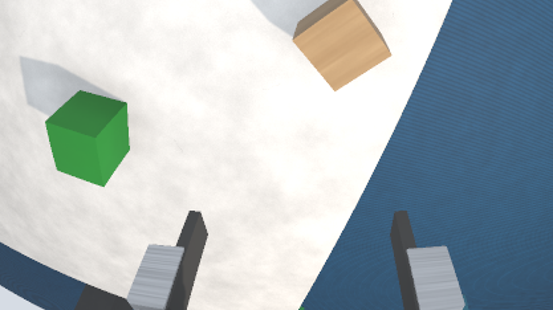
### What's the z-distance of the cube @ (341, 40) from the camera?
0.174 m

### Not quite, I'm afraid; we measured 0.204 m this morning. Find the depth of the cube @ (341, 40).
0.204 m

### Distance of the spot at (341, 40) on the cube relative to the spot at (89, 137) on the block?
0.225 m

